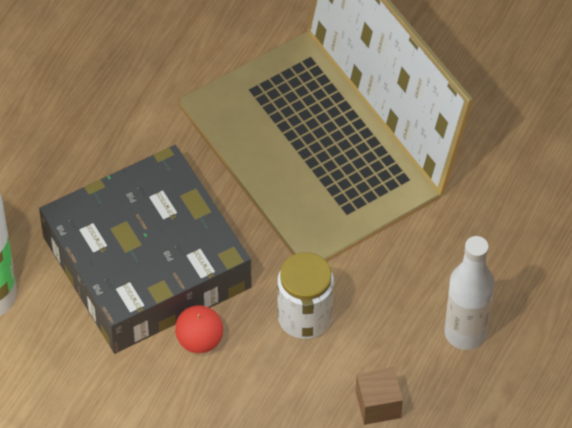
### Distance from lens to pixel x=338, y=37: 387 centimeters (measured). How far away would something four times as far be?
1548 centimeters

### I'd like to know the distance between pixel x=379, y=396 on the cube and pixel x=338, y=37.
59 centimeters

